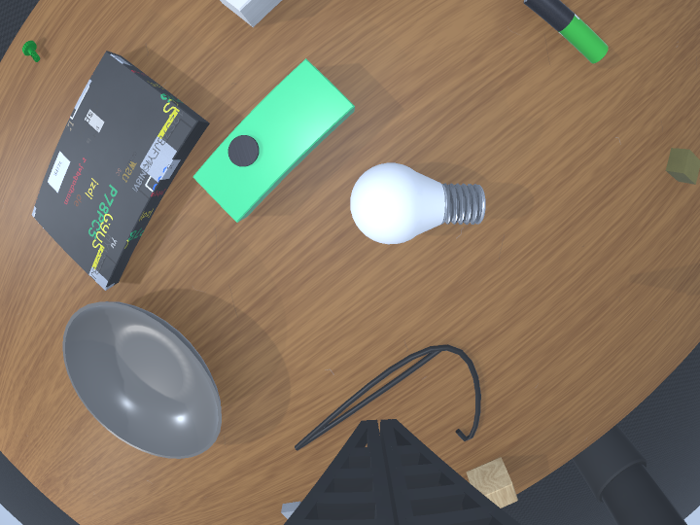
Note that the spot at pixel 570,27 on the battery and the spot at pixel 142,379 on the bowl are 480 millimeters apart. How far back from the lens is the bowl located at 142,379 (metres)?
0.29
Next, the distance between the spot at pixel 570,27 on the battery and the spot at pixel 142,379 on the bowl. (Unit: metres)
0.48
